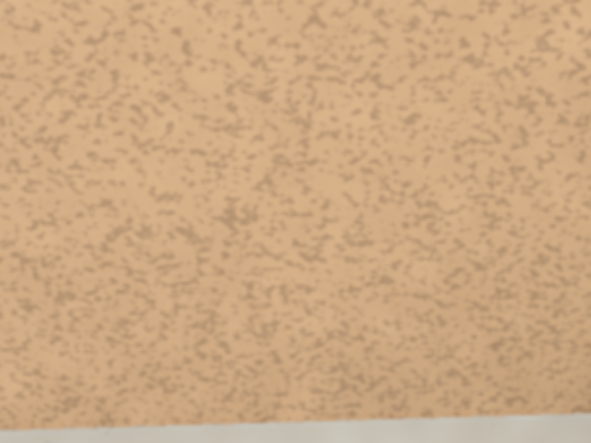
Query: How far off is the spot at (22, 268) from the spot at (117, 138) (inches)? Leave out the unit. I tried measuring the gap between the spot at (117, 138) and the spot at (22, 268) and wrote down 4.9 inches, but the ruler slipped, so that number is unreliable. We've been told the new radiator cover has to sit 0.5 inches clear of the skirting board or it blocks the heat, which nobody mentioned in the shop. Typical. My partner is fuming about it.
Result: 2.2
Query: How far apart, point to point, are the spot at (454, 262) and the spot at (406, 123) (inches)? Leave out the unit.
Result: 2.1
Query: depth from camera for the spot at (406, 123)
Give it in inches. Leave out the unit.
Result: 13.4
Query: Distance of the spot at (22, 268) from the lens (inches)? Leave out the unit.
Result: 15.1
